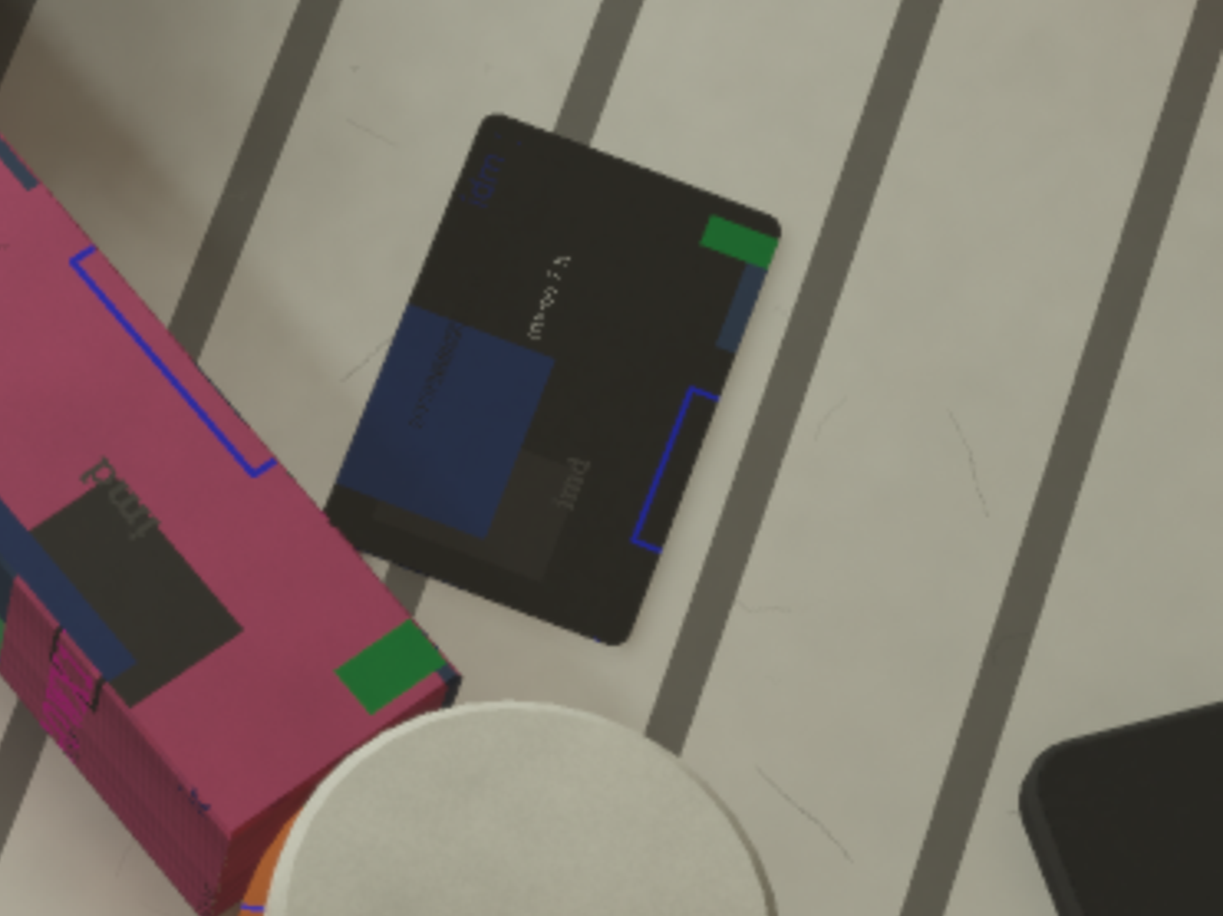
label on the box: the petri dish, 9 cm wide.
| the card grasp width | 5 cm |
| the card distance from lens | 108 cm |
